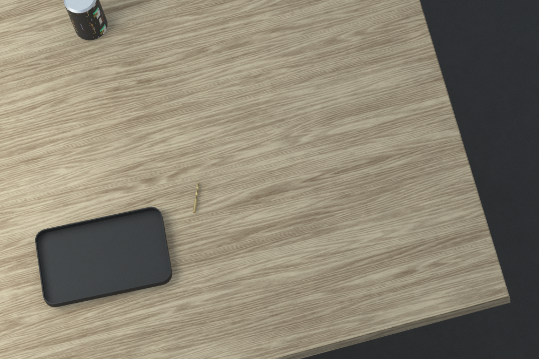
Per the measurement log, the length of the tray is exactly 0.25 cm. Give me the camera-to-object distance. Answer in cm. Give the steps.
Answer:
0.25 cm can't be right, so I'll go by the picture.
Physical span: about 24.8 cm
Opposite edges: (39, 270), (167, 243)
Apparent span = sqrt((167 - 39)^2 + (270 - 243)^2) = 131 px
Focal length: about 2700 px
Depth = focal length * physical span / apparent span = 2700 * 24.8 / 131 = 511.1 cm
